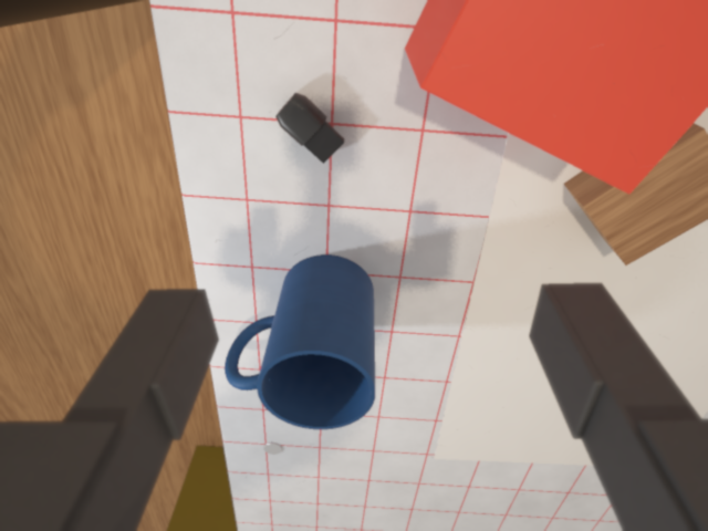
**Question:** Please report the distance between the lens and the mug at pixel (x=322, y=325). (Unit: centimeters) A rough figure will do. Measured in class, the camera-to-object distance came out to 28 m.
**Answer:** About 28cm, going by the photo. Is 28 m a typo?

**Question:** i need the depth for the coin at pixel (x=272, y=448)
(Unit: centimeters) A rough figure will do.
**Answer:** 49cm.

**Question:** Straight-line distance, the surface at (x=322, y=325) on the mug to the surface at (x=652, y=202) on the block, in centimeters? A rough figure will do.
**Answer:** 22cm.

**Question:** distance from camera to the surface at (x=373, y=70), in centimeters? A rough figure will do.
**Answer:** 27cm.

